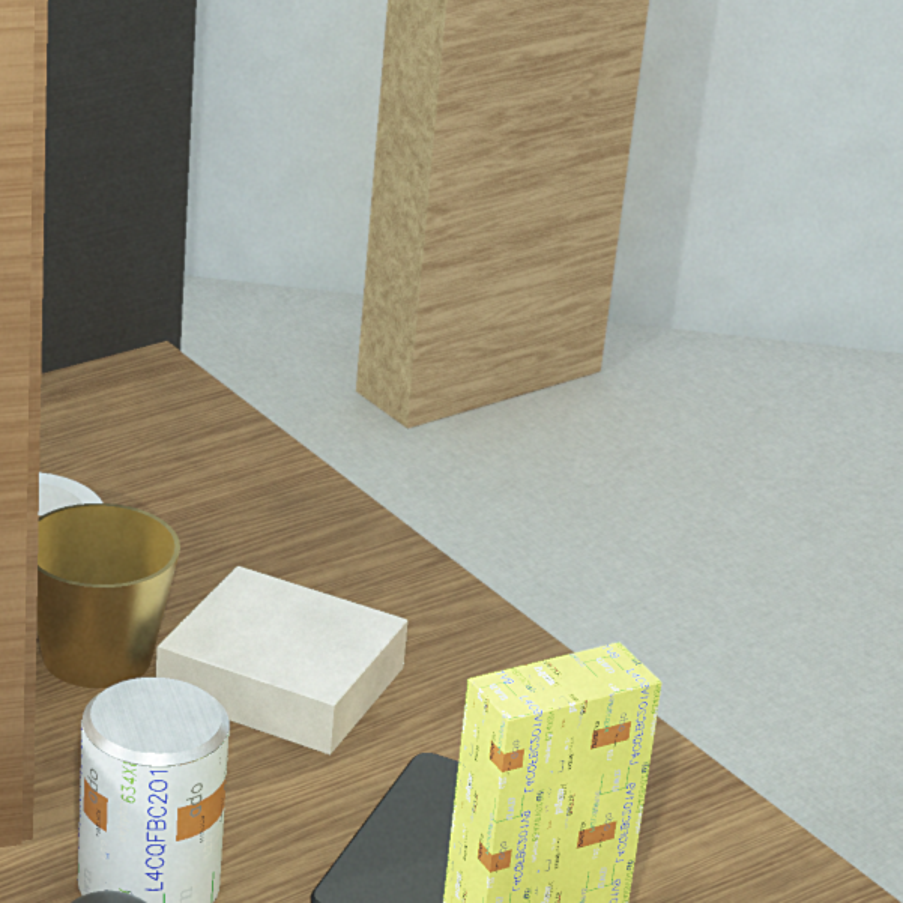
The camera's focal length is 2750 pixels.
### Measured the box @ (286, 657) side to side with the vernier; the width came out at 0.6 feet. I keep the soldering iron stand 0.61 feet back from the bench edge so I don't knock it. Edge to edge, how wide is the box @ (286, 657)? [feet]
0.6

